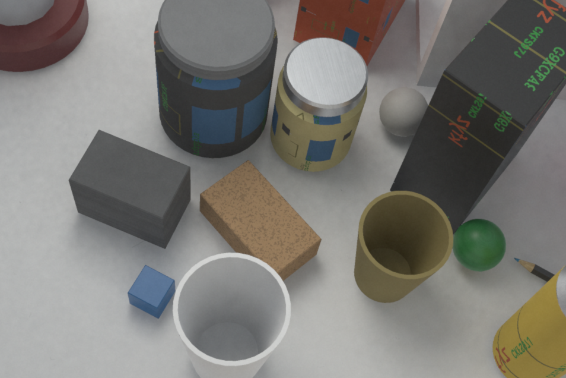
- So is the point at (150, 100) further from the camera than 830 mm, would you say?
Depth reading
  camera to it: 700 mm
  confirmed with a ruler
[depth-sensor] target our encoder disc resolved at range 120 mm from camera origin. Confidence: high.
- no
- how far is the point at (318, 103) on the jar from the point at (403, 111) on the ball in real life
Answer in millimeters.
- about 104 mm
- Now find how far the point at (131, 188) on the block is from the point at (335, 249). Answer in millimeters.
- about 163 mm
